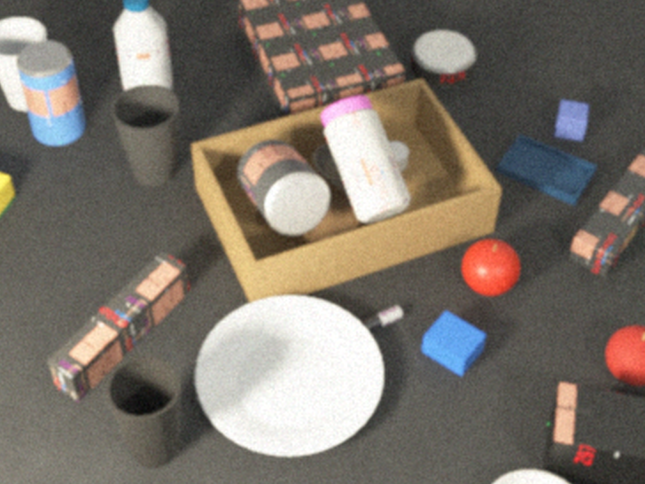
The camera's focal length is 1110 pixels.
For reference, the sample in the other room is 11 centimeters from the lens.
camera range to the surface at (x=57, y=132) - 136.7 centimeters.
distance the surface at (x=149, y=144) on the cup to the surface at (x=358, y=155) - 25 centimeters.
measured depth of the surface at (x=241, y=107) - 143.8 centimeters.
